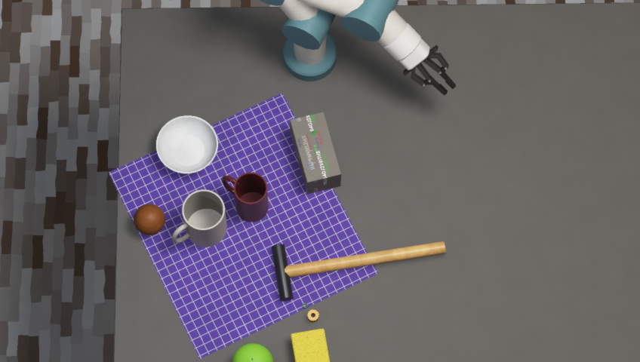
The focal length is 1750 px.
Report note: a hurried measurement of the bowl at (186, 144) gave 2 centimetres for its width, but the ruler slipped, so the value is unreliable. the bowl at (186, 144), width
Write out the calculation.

Distance ≈ 350.8 cm
Endpoints: (156, 144), (217, 144)
Apparent span = 217 - 156 = 61 px
Physical span = distance × apparent span / focal length = 350.8 × 61 / 1750 = 12.2 cm
